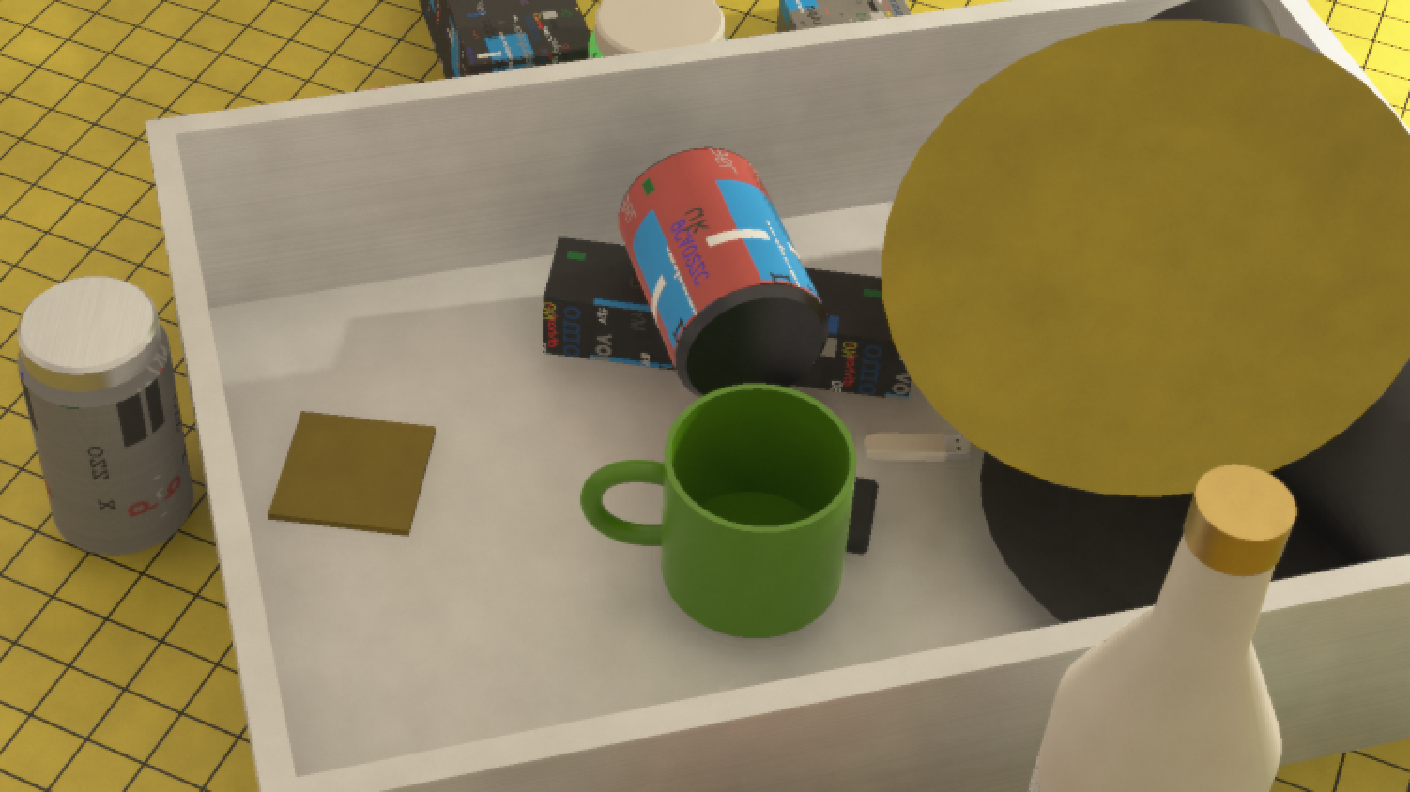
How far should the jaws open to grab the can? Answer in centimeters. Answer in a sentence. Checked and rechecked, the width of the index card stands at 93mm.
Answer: The width of the can is 7 centimetres.
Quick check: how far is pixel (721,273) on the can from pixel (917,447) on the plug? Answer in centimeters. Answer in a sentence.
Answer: Going straight from pixel (721,273) on the can to pixel (917,447) on the plug covers 14.8 centimetres.
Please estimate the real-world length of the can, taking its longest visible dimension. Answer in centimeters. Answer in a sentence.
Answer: The longest visible dimension of the can is 12.1 centimetres.
